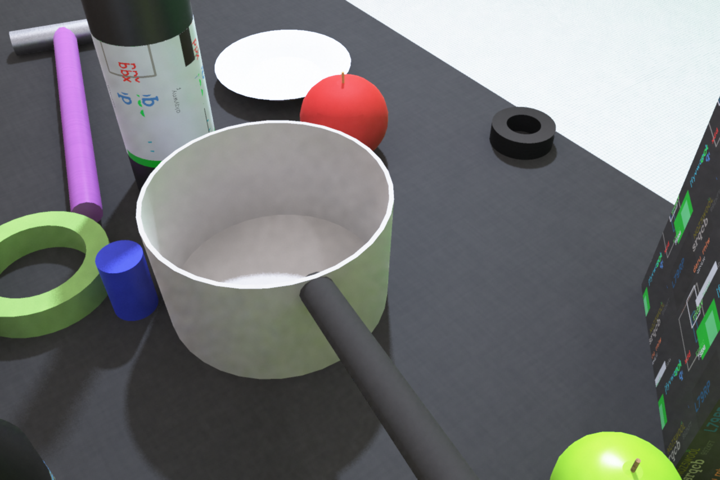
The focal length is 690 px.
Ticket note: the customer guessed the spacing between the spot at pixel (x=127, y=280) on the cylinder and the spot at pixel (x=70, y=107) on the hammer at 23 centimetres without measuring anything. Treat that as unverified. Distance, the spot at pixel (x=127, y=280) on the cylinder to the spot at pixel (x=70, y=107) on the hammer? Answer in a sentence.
Measured point to point, the spot at pixel (x=127, y=280) on the cylinder and the spot at pixel (x=70, y=107) on the hammer are 26.7 centimetres apart.

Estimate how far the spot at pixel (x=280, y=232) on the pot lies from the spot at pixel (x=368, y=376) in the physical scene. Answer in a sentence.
In the real scene, the spot at pixel (x=280, y=232) on the pot and the spot at pixel (x=368, y=376) are separated by 24.6 centimetres, point to point.

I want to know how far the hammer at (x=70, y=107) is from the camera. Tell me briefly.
The camera depth at the hammer at (x=70, y=107) is 65.9 centimetres.

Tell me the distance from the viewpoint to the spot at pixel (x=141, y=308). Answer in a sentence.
The spot at pixel (x=141, y=308) is at a depth of 49.8 centimetres.

